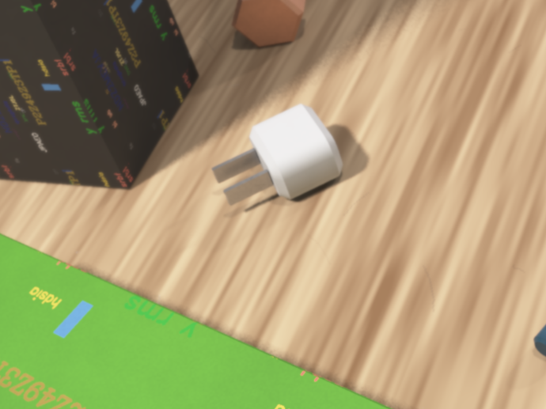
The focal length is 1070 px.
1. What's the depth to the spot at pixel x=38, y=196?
Approximately 0.389 metres
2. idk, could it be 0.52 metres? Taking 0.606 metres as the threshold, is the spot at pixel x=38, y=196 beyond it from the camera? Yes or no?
No
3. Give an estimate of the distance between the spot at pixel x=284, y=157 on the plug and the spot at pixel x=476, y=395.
Approximately 0.101 metres
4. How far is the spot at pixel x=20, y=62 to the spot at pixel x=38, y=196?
Approximately 0.062 metres
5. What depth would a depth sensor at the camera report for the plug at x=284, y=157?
Approximately 0.338 metres
